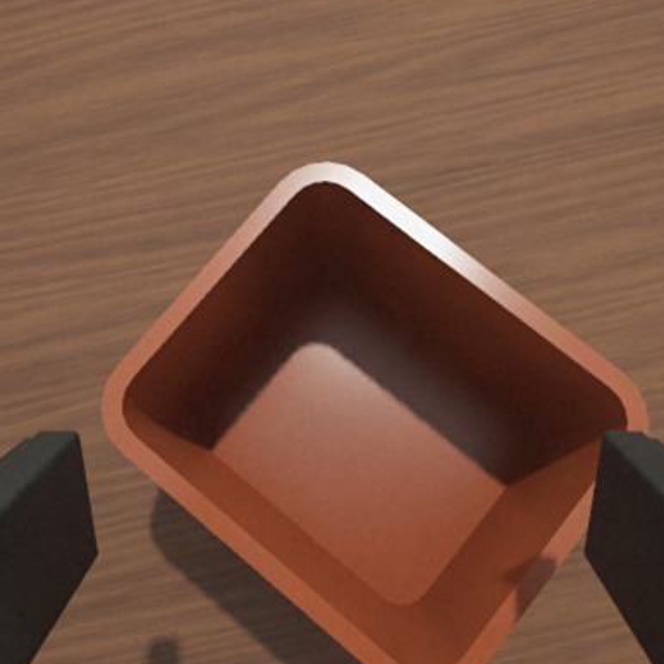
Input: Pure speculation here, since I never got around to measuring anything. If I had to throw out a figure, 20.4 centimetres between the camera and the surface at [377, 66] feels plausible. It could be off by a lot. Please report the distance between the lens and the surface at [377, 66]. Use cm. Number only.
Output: 27
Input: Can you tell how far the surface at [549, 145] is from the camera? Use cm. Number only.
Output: 25.9
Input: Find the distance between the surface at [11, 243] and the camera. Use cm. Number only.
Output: 25.7
